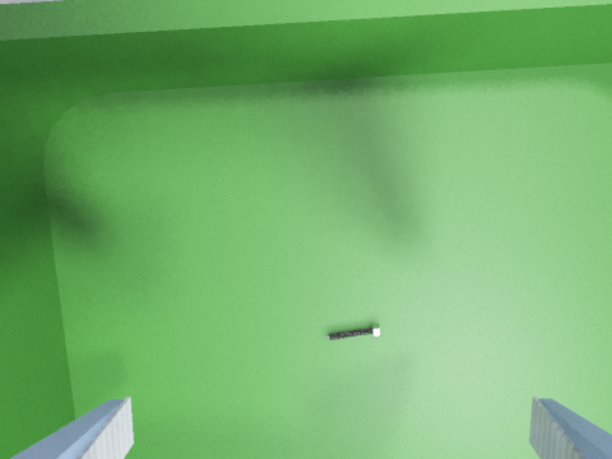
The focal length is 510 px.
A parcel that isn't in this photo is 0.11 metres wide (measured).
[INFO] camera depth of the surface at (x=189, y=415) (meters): 0.2
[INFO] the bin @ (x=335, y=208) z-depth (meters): 0.19
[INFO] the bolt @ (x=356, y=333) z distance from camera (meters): 0.19
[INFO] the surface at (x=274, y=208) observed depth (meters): 0.19
